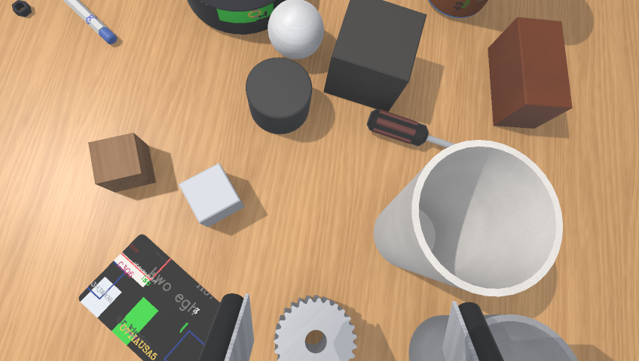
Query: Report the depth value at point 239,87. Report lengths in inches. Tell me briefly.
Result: Somewhere near 10.8 in.
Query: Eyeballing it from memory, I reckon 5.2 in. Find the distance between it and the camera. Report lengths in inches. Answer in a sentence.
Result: The camera is 10.8 in from point 239,87.
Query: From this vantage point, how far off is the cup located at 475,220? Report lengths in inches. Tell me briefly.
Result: Roughly 8.4 in from the viewpoint.
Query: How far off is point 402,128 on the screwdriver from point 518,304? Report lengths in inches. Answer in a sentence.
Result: They're about 5.7 in apart.
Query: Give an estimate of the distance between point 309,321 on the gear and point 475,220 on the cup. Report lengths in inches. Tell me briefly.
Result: Around 4.4 in.
